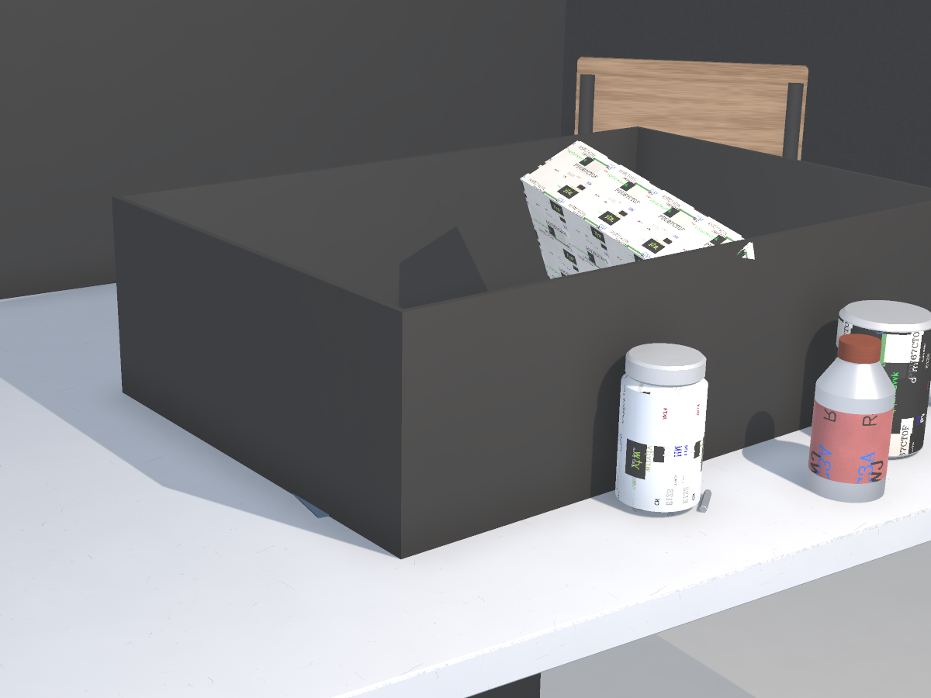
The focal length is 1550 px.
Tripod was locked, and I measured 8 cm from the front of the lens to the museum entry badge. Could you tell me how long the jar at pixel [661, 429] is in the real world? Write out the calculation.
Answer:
Depth ≈ 108.5 cm
Edges: (656, 516), (666, 344)
Size in the image = √((666 − 656)² + (516 − 344)²) = 172 px
Physical size = depth × size in the image ÷ focal length = 108.5 × 172 ÷ 1550 = 12.0 cm
